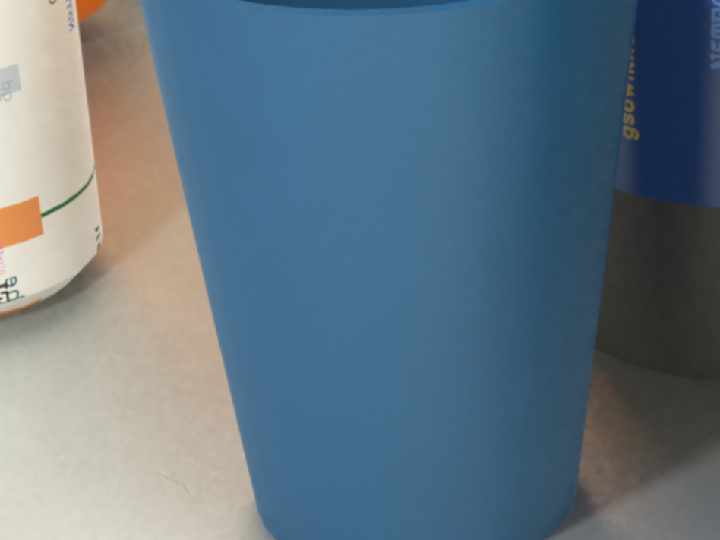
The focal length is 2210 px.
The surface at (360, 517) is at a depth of 16 inches.
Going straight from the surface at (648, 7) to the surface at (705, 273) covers 2 inches.
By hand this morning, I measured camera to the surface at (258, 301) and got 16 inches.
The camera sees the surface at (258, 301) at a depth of 16 inches.
